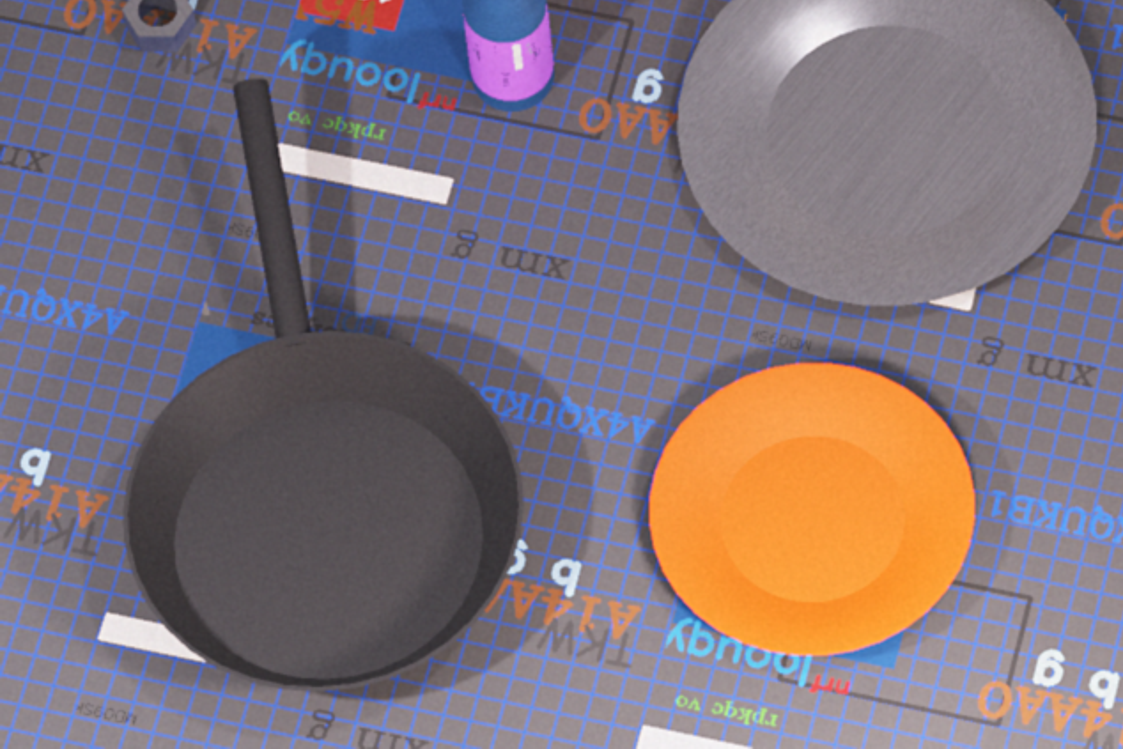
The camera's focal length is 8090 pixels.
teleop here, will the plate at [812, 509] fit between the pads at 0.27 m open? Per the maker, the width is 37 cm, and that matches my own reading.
nope

